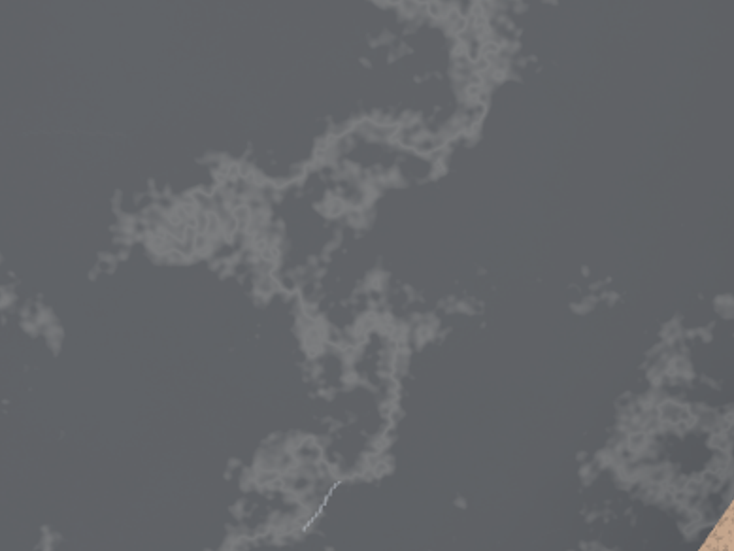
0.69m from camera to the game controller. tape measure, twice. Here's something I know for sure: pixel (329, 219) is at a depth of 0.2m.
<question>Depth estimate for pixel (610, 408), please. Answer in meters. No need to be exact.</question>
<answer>The camera is 0.21m from pixel (610, 408).</answer>
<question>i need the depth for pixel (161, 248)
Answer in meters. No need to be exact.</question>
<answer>That's 0.2m.</answer>
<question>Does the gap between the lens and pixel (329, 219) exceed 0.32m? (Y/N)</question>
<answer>N</answer>
